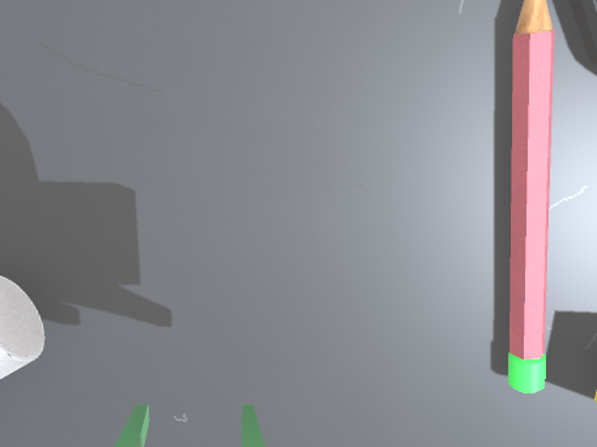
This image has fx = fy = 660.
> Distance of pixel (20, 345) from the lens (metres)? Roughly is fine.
Around 0.14 m
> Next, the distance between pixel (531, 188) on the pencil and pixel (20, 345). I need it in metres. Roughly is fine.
Around 0.11 m
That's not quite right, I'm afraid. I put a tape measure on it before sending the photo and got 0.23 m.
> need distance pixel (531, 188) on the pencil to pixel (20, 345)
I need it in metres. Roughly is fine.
0.23 m
